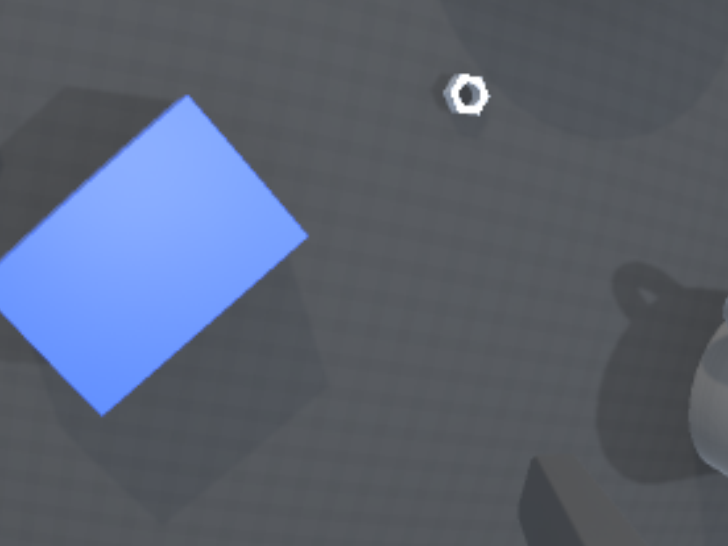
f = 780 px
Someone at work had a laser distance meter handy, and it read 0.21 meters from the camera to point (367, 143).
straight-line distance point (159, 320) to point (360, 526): 0.106 meters
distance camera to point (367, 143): 0.21 meters
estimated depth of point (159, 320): 0.164 meters
